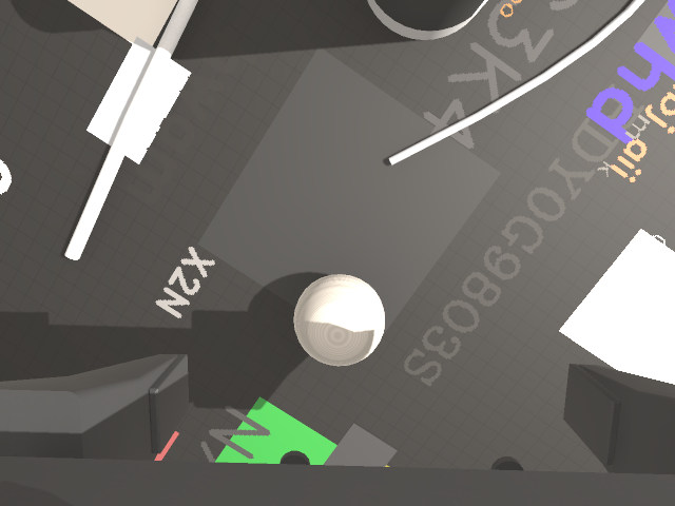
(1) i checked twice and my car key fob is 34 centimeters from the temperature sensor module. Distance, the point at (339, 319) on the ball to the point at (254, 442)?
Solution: Roughly 9.9 centimeters.
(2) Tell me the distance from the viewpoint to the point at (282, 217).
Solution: Roughly 22.4 centimeters.
